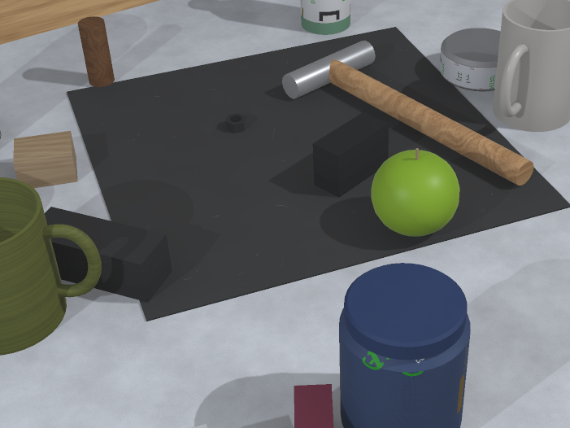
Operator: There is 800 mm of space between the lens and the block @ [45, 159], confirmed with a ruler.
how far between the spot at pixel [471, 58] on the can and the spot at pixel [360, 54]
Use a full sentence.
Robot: Between the spot at pixel [471, 58] on the can and the spot at pixel [360, 54], the distance is 108 mm.
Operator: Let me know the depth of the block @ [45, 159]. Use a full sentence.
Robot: The block @ [45, 159] is at a depth of 800 mm.
